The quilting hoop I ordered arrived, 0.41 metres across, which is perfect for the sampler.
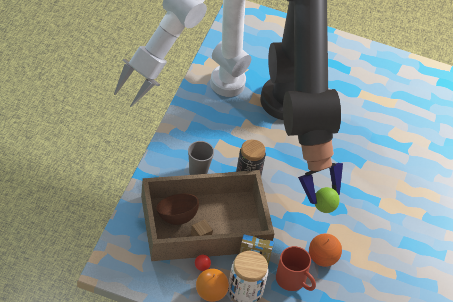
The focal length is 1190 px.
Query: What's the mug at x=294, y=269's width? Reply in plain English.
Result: I'd put it at 0.08 metres.
